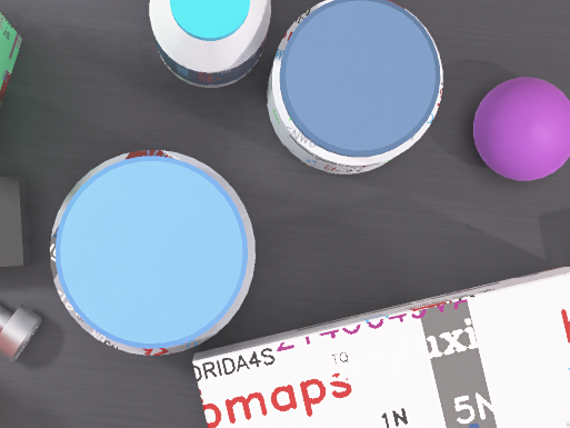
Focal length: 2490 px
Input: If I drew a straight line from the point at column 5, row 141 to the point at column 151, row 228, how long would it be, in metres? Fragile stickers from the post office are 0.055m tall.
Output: Approximately 0.125m
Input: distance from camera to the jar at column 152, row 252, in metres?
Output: Approximately 0.952m
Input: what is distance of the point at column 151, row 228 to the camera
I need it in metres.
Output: Approximately 0.952m
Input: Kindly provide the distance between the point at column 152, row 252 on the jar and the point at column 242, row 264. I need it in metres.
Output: Approximately 0.035m
